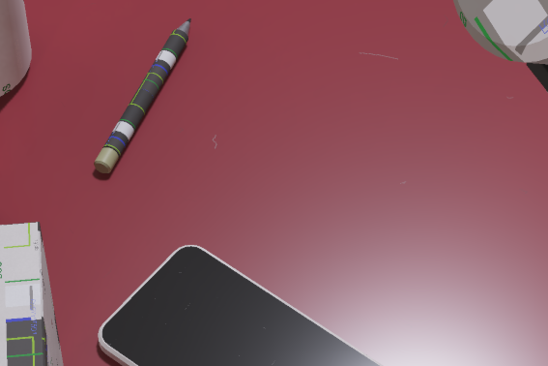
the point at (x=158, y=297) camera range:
100.4 cm
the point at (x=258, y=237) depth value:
103.7 cm
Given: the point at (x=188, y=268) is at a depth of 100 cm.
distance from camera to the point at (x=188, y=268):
100 cm
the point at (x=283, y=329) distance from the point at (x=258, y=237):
6.3 cm
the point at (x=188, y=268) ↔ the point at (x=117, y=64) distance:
14.9 cm
